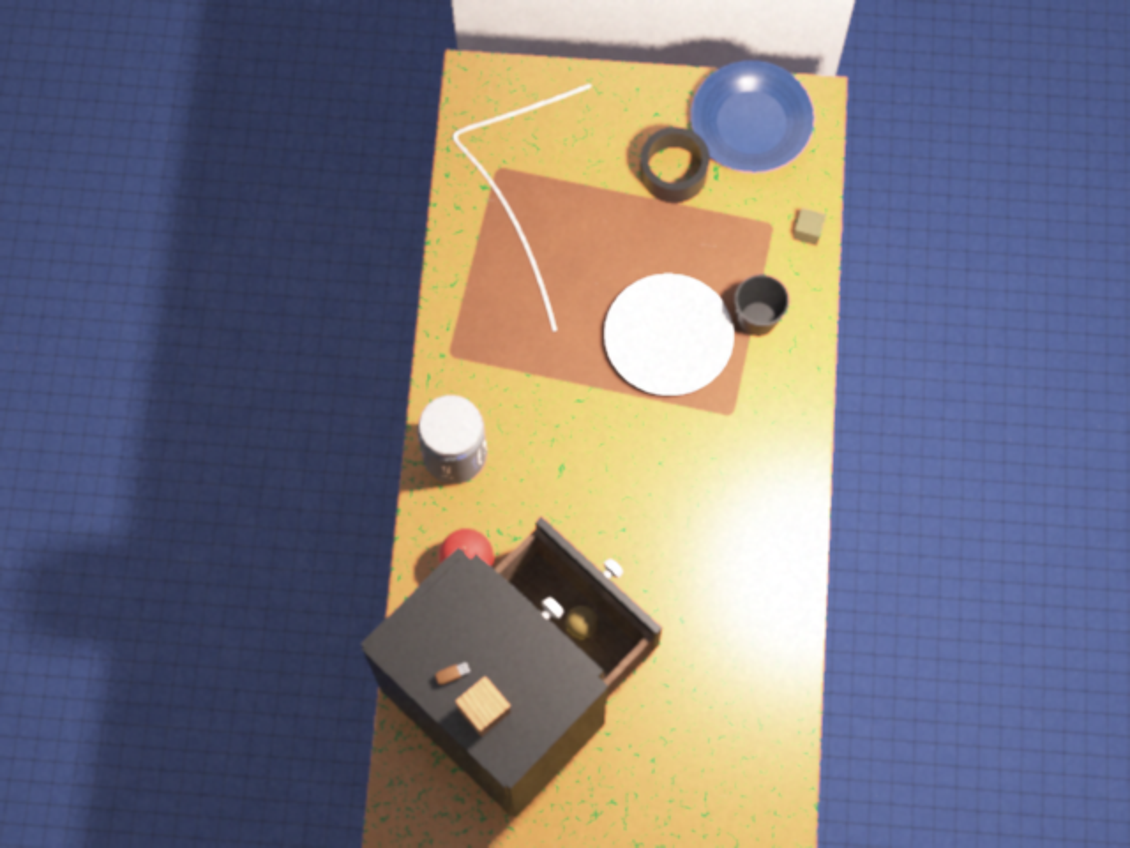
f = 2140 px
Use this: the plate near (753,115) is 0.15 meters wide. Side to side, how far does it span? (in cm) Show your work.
Actual span = 15.0 cm (your figure)
Answer: 15.0 cm
